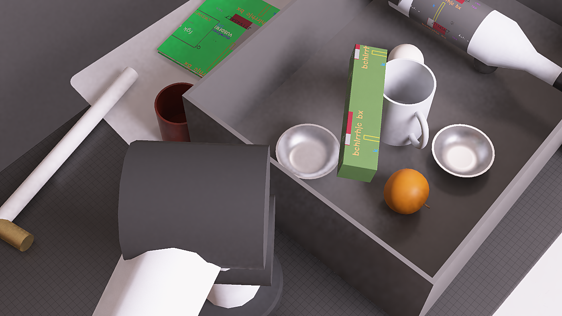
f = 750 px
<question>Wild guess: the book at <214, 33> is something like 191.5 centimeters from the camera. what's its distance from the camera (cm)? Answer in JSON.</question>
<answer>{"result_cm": 124.3}</answer>
